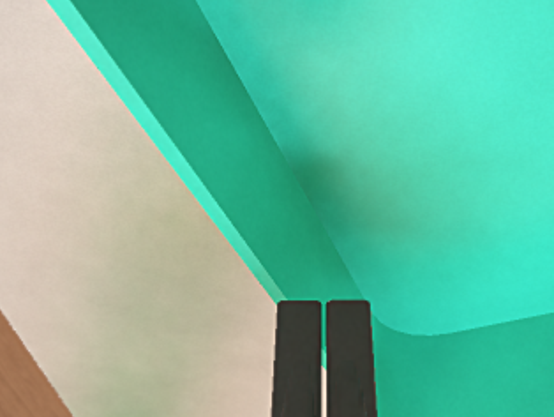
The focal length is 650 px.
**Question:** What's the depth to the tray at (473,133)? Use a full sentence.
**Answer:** In camera coordinates, the tray at (473,133) has a depth of 18 cm.

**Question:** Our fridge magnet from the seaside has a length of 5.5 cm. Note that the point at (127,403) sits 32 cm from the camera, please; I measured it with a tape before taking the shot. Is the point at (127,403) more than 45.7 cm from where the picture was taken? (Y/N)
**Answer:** N.

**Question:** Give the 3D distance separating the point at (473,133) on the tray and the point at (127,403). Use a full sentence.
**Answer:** A straight line from the point at (473,133) on the tray to the point at (127,403) would be 22.1 cm long.

